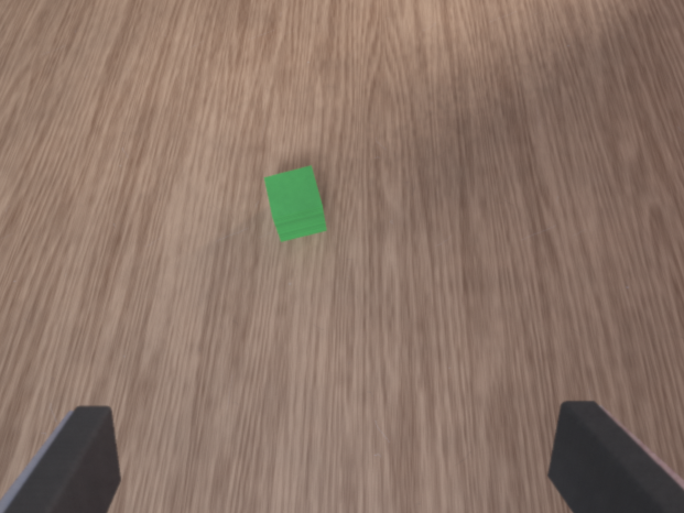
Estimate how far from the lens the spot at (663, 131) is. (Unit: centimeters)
44.3 cm
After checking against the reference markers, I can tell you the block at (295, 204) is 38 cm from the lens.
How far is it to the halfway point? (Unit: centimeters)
19 cm
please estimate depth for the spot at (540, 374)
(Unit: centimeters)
35.3 cm
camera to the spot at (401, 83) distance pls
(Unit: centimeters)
48.1 cm
